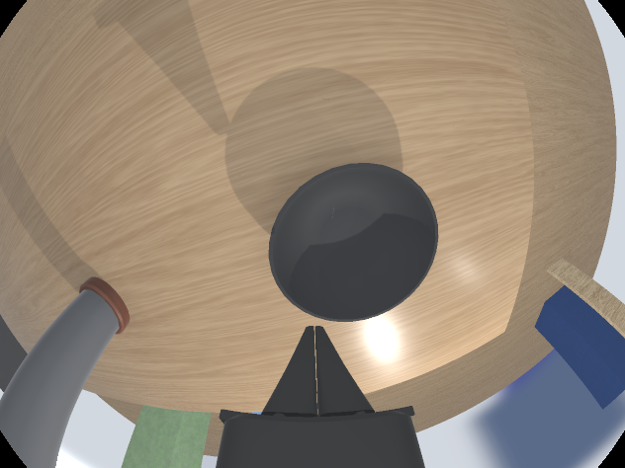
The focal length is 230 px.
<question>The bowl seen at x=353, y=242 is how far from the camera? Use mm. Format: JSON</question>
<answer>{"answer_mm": 208}</answer>
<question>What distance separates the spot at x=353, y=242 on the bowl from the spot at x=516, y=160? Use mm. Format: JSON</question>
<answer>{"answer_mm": 229}</answer>
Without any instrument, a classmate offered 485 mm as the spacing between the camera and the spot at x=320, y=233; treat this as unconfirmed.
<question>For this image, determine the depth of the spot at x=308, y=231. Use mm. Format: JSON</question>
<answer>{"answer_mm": 199}</answer>
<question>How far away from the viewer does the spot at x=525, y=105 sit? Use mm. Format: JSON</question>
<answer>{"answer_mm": 161}</answer>
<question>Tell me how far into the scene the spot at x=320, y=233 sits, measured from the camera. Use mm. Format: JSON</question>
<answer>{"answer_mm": 202}</answer>
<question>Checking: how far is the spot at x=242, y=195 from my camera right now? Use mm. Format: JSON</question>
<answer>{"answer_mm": 188}</answer>
